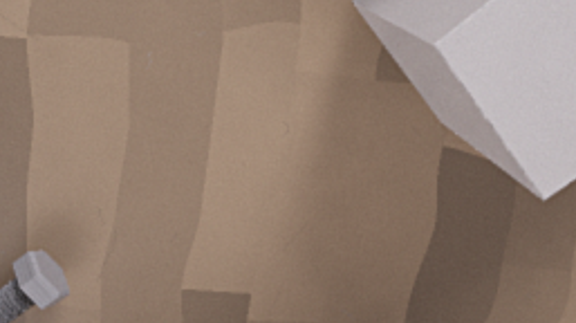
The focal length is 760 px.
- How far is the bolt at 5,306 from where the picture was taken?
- 20.6 centimetres
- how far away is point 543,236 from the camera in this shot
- 24.6 centimetres
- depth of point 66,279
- 21.9 centimetres
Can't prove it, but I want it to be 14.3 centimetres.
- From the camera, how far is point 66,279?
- 21.9 centimetres
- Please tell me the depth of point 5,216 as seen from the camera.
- 20.9 centimetres
